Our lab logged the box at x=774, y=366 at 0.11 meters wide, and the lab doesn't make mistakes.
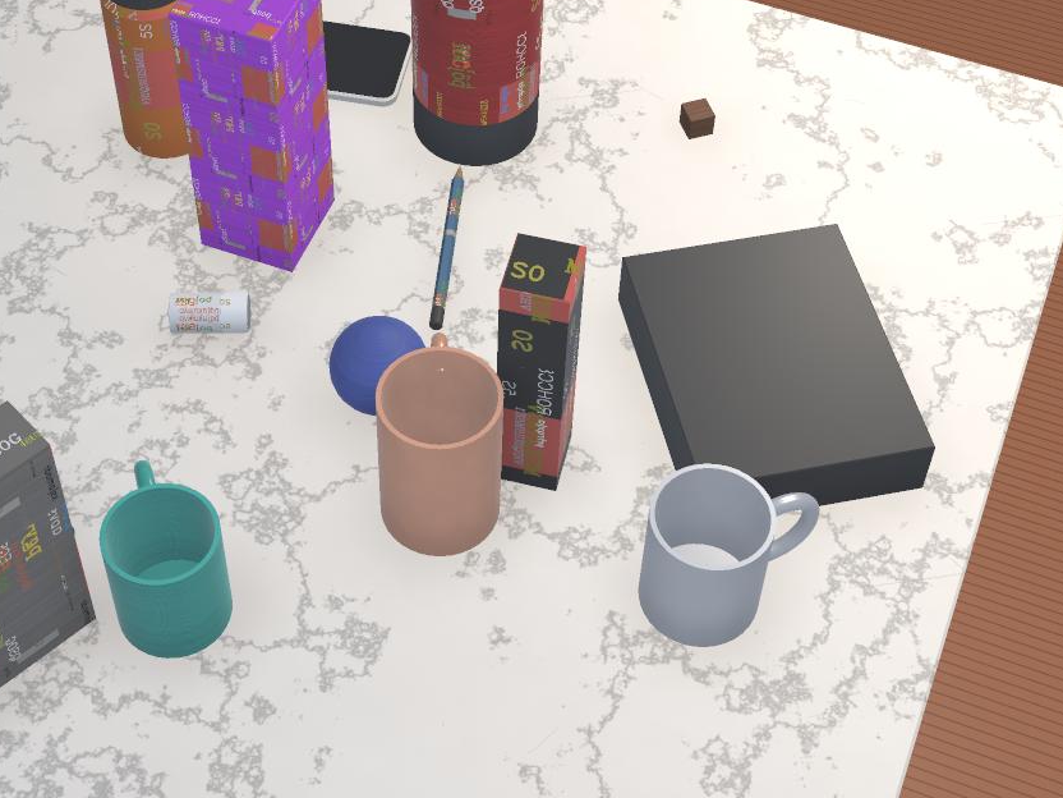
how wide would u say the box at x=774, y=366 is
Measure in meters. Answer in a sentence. In reality, the box at x=774, y=366 is 0.11 meters wide.
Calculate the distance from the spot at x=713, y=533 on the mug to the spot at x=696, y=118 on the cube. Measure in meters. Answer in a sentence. Going straight from the spot at x=713, y=533 on the mug to the spot at x=696, y=118 on the cube covers 0.251 meters.
